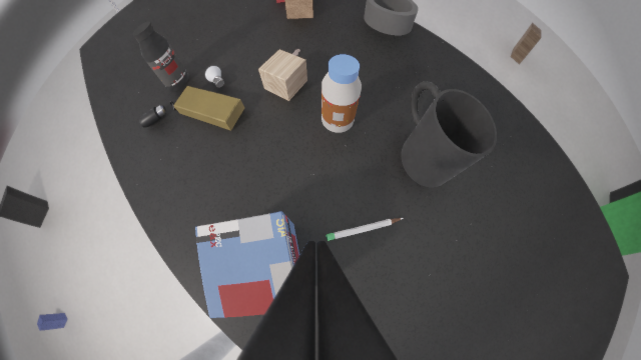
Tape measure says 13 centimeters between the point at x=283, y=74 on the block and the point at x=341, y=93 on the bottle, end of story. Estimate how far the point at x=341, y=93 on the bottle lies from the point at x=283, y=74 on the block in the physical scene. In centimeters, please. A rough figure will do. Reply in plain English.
The answer is 13 centimeters.
